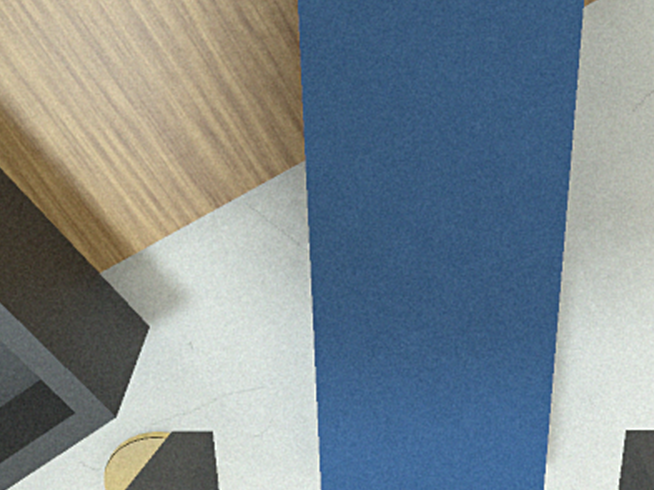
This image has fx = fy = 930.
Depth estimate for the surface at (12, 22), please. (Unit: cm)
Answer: 14.7 centimeters
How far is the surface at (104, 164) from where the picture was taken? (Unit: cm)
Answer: 15.6 centimeters
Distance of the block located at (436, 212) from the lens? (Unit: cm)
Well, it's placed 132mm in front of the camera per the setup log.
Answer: 13.2 centimeters
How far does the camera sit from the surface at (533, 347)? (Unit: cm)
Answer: 14.1 centimeters
